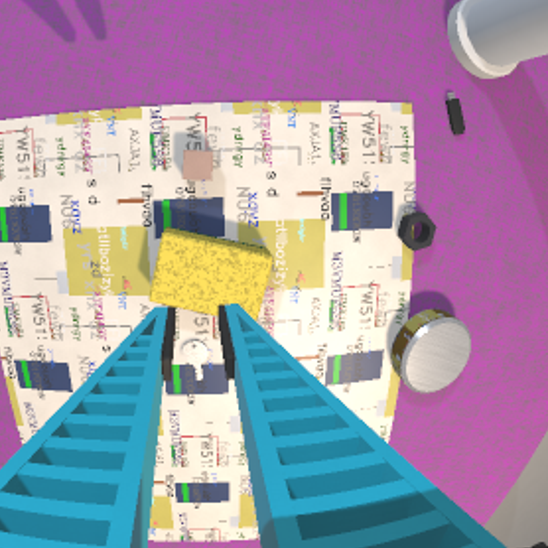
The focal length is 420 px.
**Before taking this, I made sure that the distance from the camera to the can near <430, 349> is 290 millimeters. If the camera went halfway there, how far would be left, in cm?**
14.5

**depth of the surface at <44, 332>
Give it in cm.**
26.8

